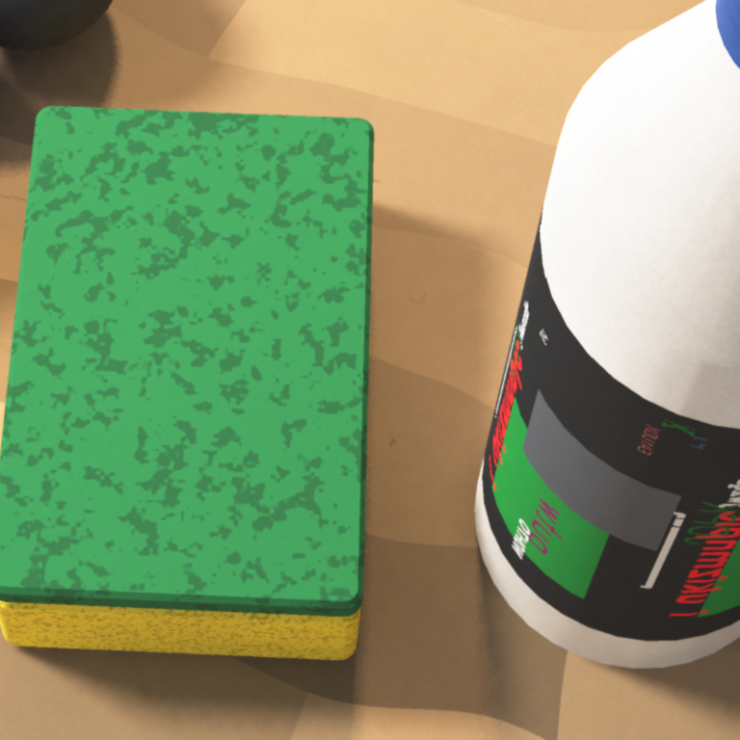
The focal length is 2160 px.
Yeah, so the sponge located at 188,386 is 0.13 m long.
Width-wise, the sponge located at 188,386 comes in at 0.081 m.
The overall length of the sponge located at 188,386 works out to 0.13 m.
